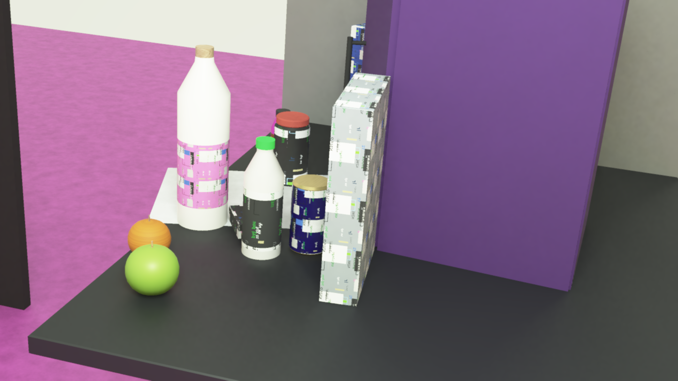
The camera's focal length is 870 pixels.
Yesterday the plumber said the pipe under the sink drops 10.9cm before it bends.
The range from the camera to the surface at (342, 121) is 118.4cm.
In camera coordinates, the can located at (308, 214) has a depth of 139.9cm.
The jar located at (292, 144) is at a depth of 167.3cm.
